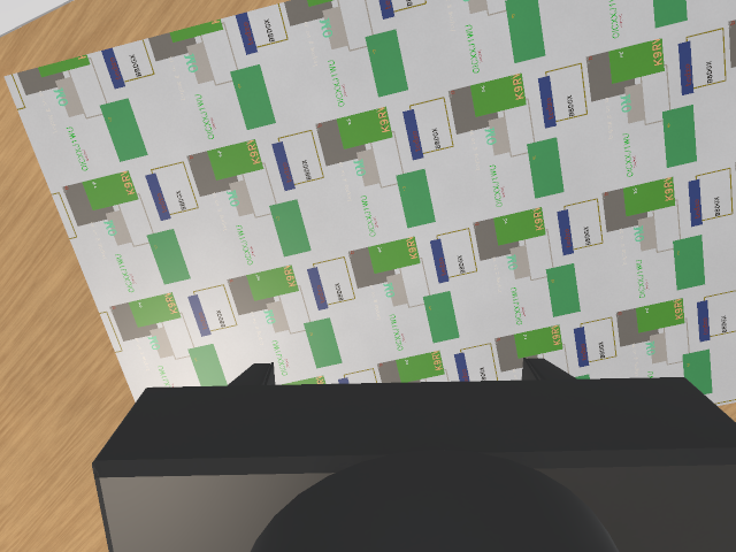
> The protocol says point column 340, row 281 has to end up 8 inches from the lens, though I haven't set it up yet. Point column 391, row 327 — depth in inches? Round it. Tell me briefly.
It's 10 inches away.
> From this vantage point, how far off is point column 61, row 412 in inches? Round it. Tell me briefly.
Estimated at 10 inches.
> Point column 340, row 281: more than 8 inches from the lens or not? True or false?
true
